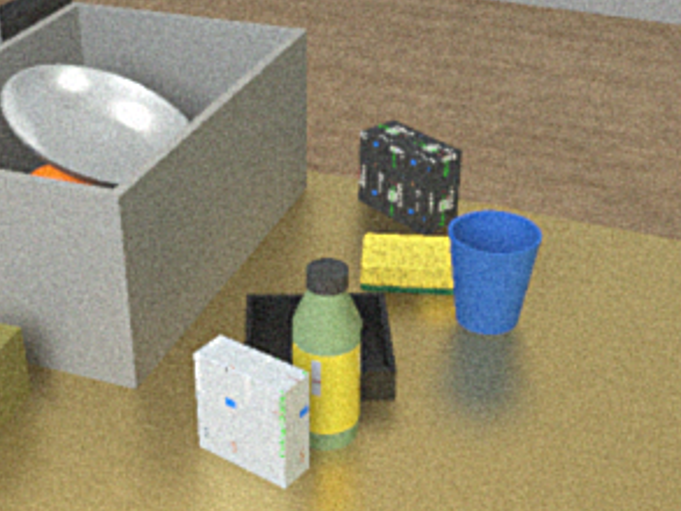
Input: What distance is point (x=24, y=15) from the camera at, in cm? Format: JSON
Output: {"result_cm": 295.1}
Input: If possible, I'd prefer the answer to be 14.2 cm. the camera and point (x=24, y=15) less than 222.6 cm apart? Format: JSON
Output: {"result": false}
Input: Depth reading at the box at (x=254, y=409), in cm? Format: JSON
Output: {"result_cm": 80}
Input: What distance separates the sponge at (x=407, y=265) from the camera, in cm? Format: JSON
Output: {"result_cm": 103.3}
